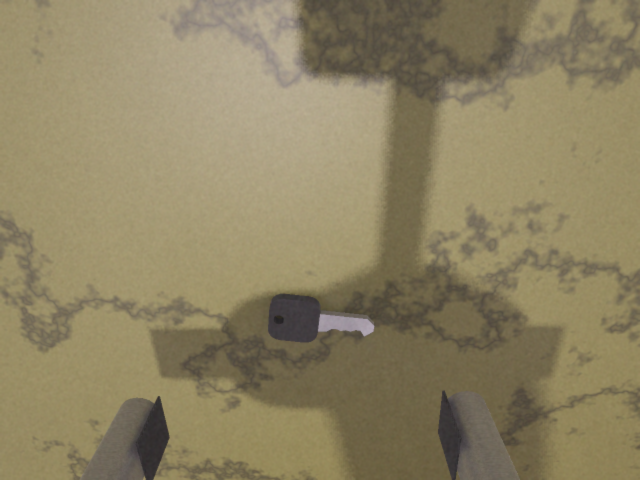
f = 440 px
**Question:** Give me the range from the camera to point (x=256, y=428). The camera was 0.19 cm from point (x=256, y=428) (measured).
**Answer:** 0.19 cm can't be right. It looks like about 0.19 m.

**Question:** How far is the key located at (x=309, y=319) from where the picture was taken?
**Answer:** ~0.16 m

